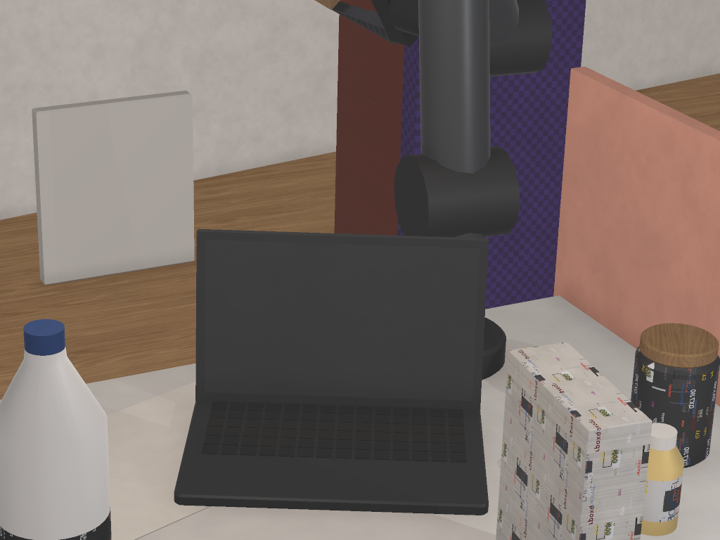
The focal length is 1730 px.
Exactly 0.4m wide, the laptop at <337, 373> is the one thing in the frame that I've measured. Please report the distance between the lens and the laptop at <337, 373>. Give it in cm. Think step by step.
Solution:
Real size ≈ 40.0 cm, as given
Edge pixels: (195, 367), (481, 376)
Size in the image = √((481 − 195)² + (376 − 367)²) = 286 px
Depth = focal length × real size / size in the image = 1730 × 40.0 / 286 = 242.0 cm
